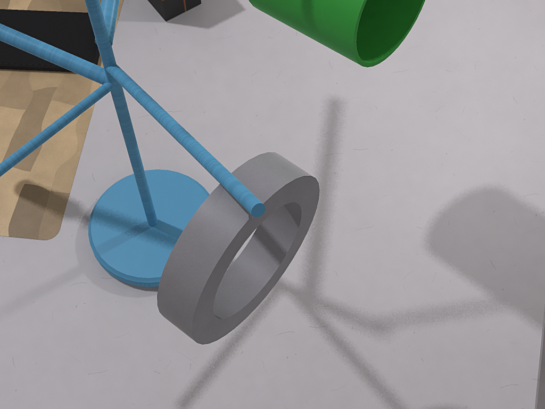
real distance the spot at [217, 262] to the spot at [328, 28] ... 6.7 in
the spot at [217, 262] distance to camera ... 15.7 in
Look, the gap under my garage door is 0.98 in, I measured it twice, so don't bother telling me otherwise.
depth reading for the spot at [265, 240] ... 19.3 in
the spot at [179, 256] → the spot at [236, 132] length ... 14.8 in
